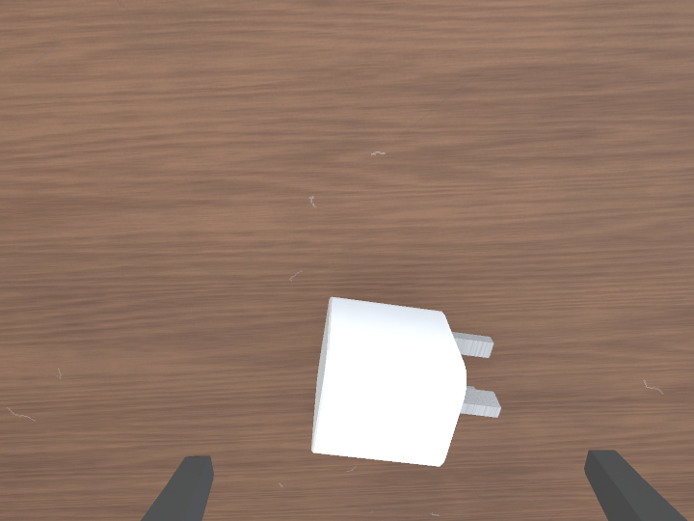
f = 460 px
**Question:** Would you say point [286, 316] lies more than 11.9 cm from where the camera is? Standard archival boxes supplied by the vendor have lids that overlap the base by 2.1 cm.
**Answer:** Yes.

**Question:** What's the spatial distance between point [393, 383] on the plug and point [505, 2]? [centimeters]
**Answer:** 11.4 cm.

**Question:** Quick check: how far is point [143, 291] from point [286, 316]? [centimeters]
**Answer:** 5.3 cm.

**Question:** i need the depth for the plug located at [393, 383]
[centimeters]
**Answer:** 13.2 cm.

